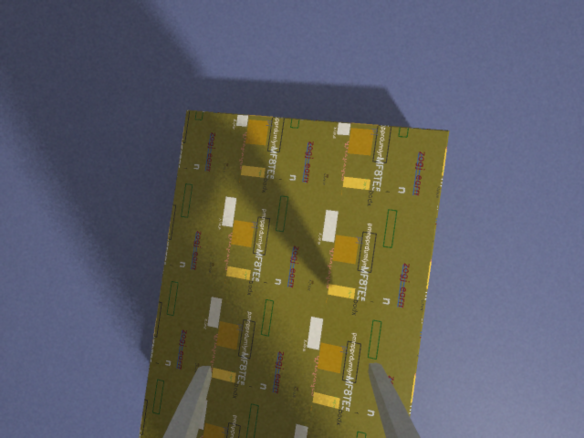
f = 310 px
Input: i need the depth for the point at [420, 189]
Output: The distance from the camera to the point at [420, 189] is 14.9 cm.
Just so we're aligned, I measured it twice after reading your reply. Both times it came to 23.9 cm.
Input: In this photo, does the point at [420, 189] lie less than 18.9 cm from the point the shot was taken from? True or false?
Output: false
